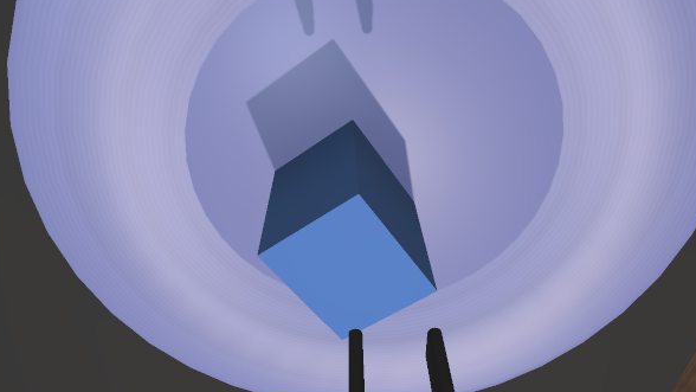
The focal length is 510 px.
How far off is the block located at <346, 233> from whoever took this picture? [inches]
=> 6.2 inches
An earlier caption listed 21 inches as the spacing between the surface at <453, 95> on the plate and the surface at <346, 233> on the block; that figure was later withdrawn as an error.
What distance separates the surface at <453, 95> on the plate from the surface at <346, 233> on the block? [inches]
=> 3 inches
